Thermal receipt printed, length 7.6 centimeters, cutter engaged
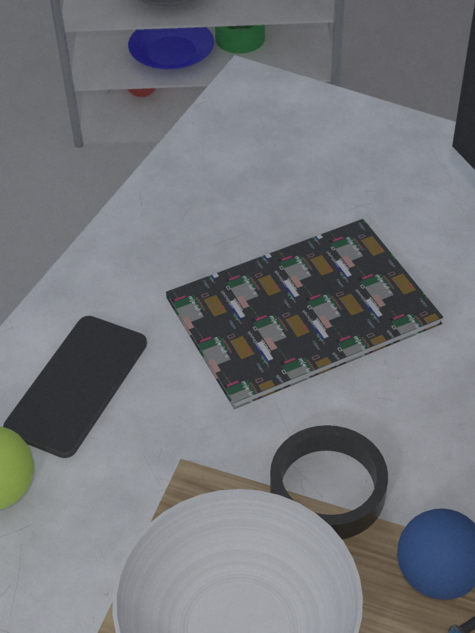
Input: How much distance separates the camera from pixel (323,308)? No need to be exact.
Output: 104 centimeters
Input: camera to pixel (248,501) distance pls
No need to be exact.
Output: 86 centimeters
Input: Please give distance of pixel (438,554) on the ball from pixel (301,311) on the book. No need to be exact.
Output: 30 centimeters
